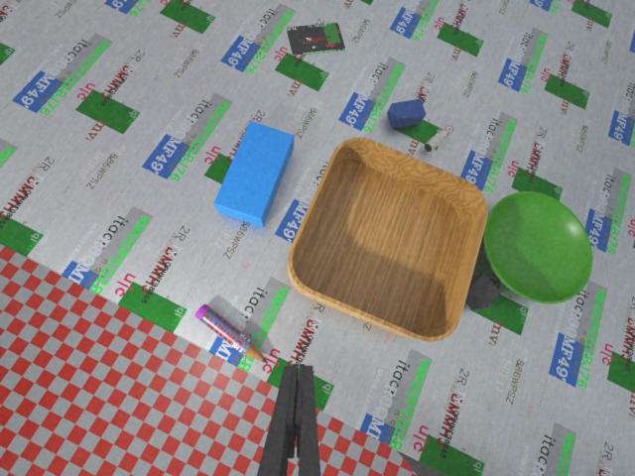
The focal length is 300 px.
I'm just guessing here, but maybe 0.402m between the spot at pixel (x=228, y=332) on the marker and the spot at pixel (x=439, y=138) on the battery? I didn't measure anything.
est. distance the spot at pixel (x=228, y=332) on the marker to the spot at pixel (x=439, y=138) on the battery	0.388m
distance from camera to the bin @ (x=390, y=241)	0.408m
